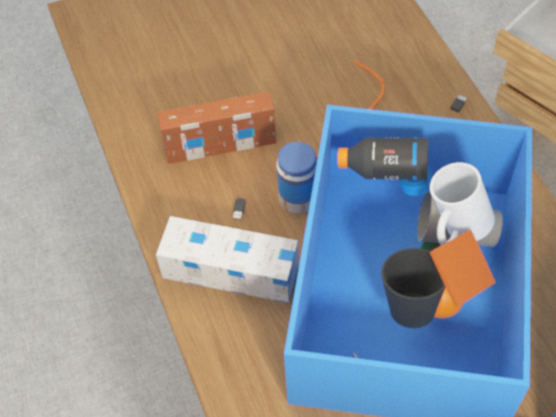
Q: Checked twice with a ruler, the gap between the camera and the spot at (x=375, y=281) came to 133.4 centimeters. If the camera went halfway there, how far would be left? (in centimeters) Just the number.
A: 66.7
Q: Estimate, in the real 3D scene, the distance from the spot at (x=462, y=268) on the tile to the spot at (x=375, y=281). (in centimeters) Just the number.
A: 19.7
